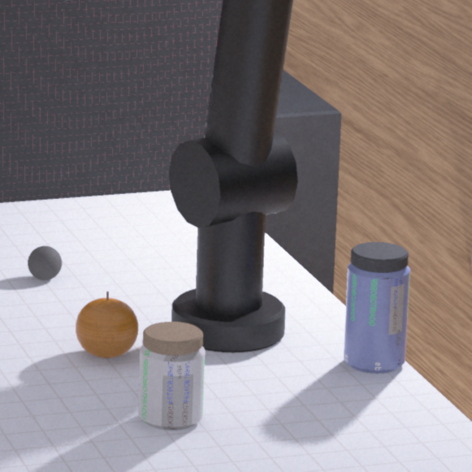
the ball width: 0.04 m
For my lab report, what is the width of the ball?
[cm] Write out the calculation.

Real size = 4.0 cm (given)
There's nothing to calculate: the width is 4.0 cm.
